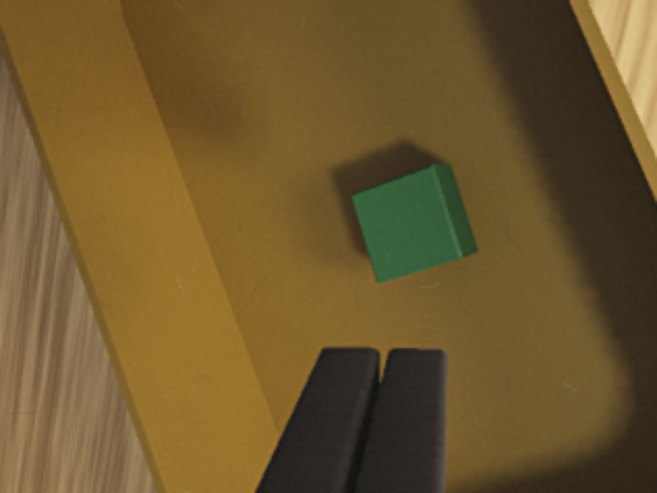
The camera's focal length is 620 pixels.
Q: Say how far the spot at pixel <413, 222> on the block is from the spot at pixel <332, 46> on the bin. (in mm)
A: 74
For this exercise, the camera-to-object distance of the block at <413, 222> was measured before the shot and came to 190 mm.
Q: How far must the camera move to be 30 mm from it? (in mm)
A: 160
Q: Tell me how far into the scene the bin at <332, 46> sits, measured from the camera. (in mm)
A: 219
